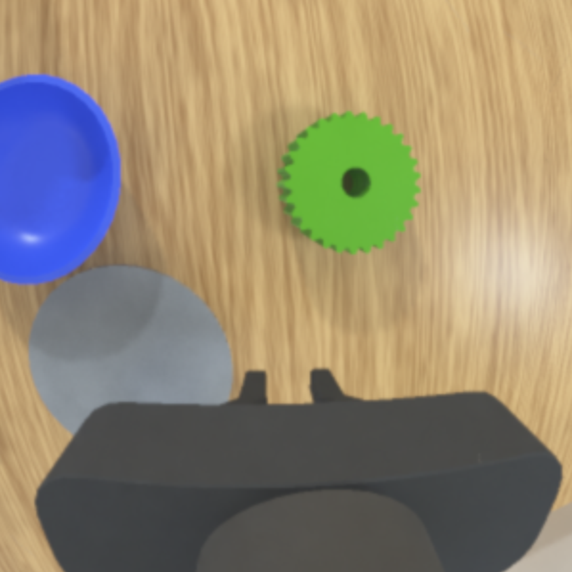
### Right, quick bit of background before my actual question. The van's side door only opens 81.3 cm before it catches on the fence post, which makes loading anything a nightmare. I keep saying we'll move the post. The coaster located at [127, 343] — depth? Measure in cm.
Close to 17.2 cm.

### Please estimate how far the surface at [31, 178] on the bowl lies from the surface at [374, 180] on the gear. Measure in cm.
That's roughly 14 cm.

